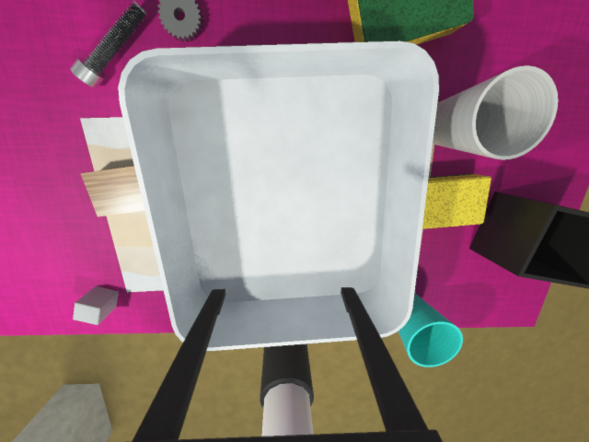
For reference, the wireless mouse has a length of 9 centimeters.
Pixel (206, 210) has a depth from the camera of 32 centimeters.
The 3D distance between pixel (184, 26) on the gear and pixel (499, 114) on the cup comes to 34 centimeters.
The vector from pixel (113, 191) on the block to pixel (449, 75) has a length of 41 centimeters.
